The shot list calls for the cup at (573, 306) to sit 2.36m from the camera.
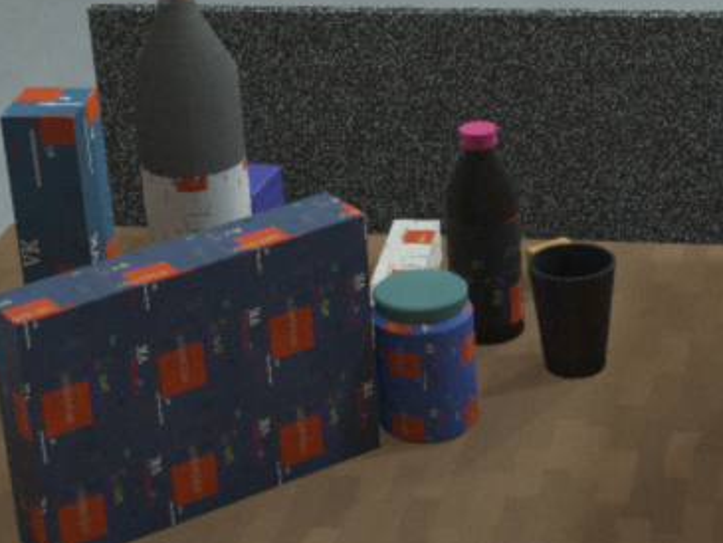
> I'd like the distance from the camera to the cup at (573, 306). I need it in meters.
1.83
